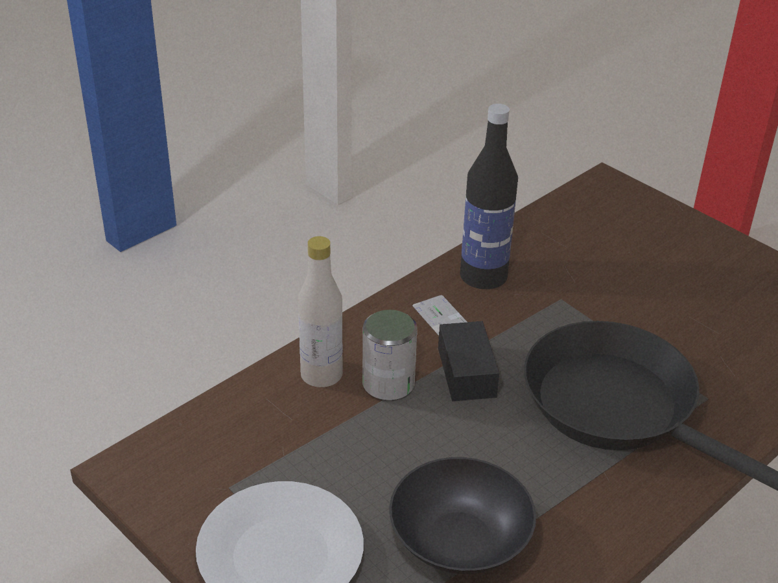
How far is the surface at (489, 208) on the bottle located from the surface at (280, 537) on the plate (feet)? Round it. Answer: 2 feet.
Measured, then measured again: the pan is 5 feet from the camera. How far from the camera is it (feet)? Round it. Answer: 5 feet.
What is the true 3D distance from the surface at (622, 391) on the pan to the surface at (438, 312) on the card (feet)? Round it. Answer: 1 foot.
